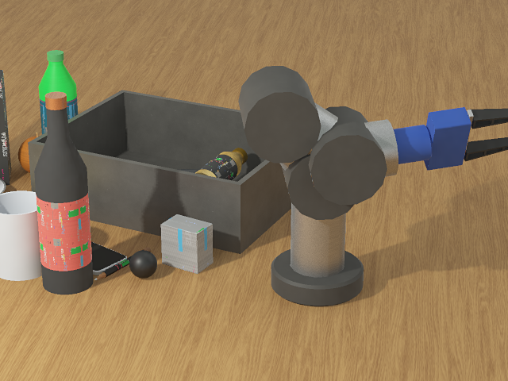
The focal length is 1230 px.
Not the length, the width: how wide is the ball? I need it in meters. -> It measures about 0.04m.
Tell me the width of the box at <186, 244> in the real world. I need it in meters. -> I'd estimate 0.08m.
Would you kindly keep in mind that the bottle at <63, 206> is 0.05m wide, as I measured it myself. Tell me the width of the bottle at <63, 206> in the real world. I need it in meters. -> I'll go with the given 0.05m.
